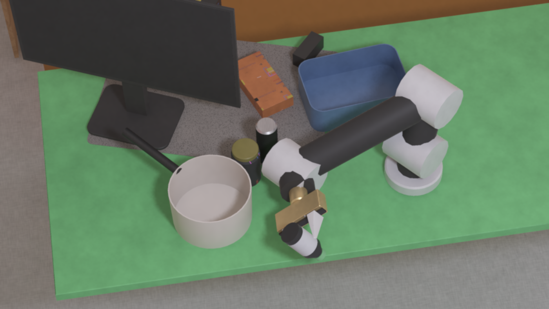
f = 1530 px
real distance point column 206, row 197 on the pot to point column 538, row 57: 3.2 feet
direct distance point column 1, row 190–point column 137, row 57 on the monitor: 4 feet
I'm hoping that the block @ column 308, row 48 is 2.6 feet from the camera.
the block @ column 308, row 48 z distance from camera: 13.1 feet
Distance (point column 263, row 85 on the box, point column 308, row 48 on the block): 0.5 feet
